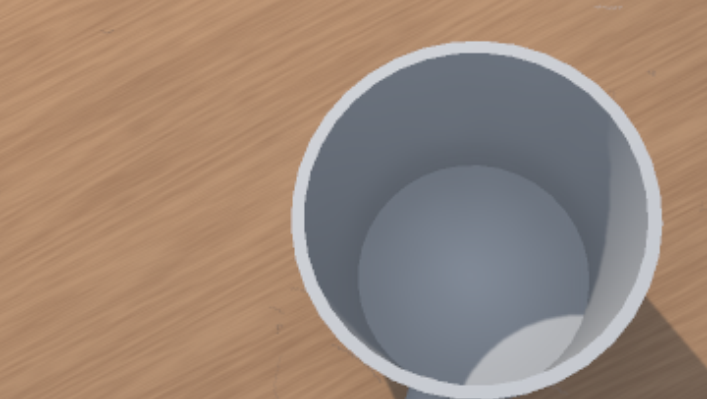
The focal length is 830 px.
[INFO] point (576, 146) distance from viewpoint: 0.225 meters
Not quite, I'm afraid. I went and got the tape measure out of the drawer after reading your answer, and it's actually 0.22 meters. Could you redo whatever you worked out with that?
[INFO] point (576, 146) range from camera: 0.22 meters
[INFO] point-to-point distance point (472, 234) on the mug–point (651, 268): 0.104 meters
